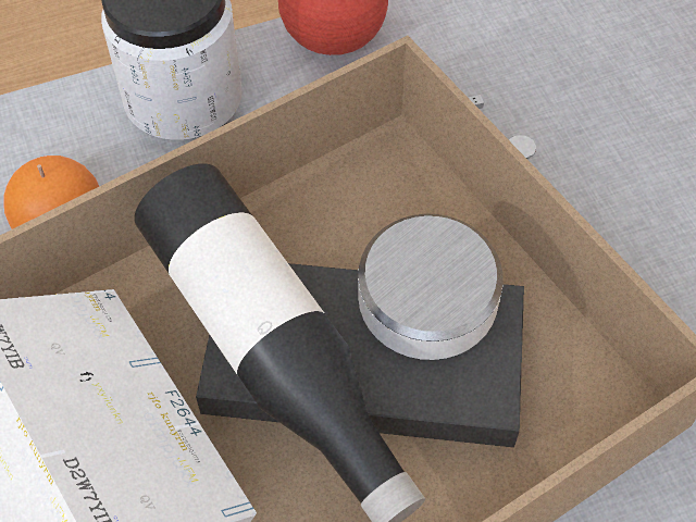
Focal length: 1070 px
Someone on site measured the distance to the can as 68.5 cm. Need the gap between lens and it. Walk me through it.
Distance ≈ 68.5 cm (as stated)
There's nothing to calculate: the depth is 68.5 cm.
